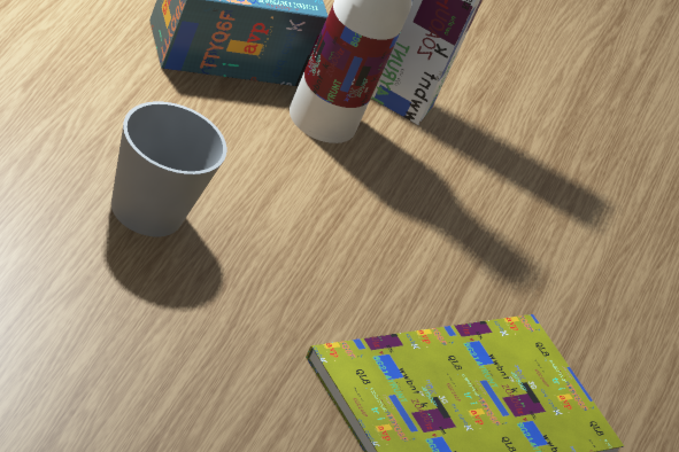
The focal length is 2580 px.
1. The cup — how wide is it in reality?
0.07 metres.
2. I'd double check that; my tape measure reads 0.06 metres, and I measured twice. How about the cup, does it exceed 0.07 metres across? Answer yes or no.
No.
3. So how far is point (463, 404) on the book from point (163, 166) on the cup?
0.24 metres.
